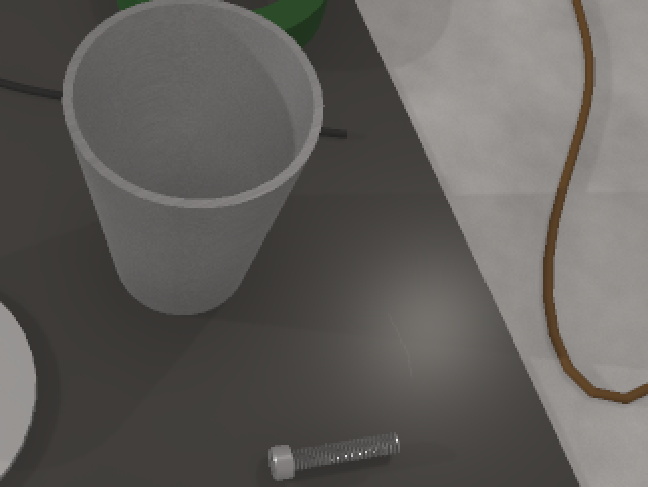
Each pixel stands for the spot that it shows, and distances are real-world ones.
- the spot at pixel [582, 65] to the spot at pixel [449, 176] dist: 11 centimeters.
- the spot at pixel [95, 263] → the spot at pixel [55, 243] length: 1.9 centimeters.
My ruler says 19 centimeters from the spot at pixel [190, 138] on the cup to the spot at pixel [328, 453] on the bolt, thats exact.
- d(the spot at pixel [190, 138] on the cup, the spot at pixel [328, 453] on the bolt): 19 centimeters.
